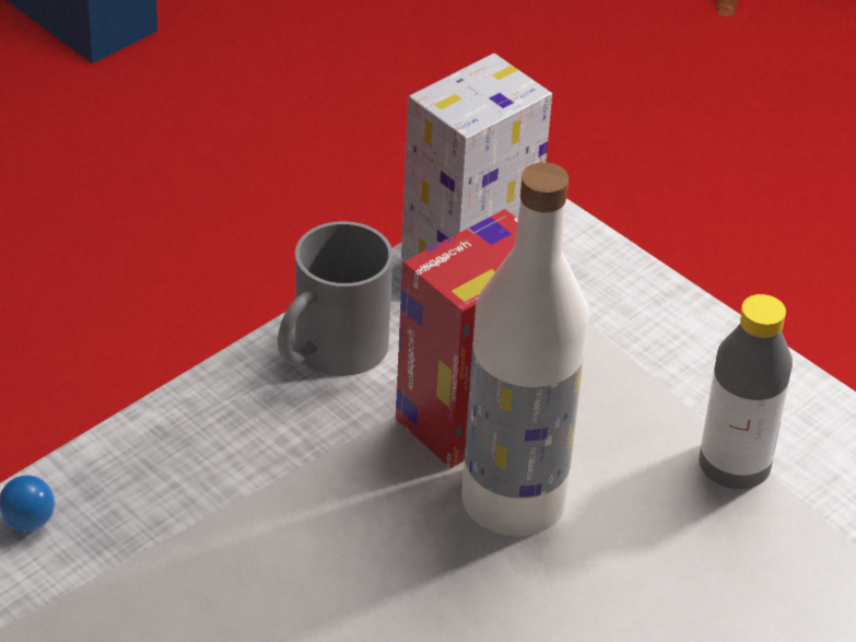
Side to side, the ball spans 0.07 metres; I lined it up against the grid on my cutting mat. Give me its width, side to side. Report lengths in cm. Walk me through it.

True span ~ 7.0 cm (as stated)
There's nothing to calculate: the width is 7.0 cm.
